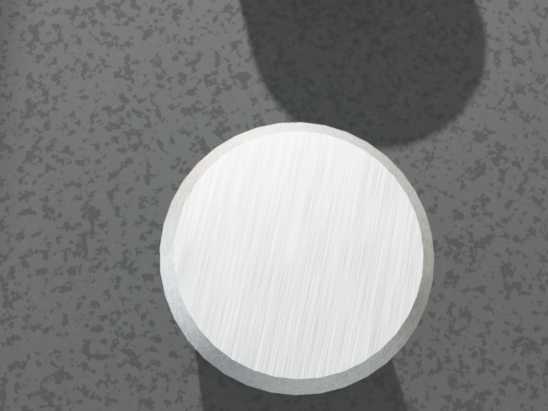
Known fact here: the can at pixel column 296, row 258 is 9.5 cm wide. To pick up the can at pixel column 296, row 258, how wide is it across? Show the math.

Physical span = 9.5 cm (given)
No estimate is needed, so the answer is 9.5 cm.
